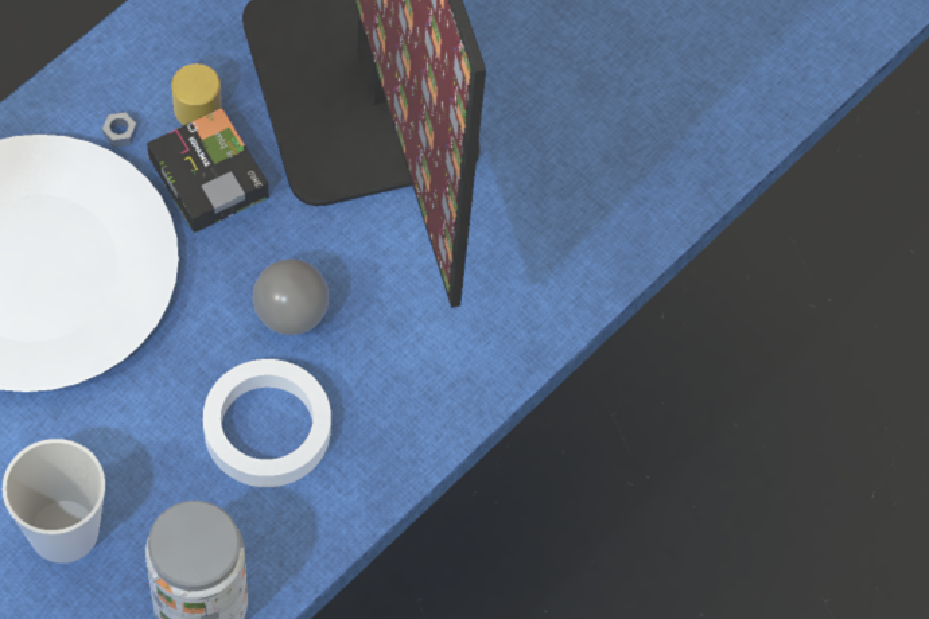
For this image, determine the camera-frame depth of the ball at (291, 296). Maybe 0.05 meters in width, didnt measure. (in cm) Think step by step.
Real span ≈ 6.1 cm
Edge pixels: (253, 296), (327, 296)
Span in pixels = 327 − 253 = 74 px
Focal length ≈ 2650 px
Distance from the camera = focal length × real span ÷ span in pixels = 2650 × 6.1 ÷ 74 = 218.4 cm
